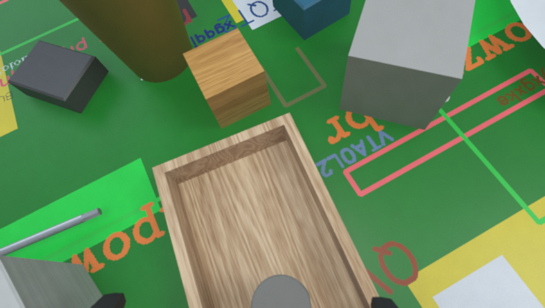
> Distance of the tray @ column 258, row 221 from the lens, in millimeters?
190 millimetres
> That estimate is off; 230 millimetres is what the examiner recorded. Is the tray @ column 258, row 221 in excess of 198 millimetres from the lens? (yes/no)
yes
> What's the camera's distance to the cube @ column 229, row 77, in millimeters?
229 millimetres
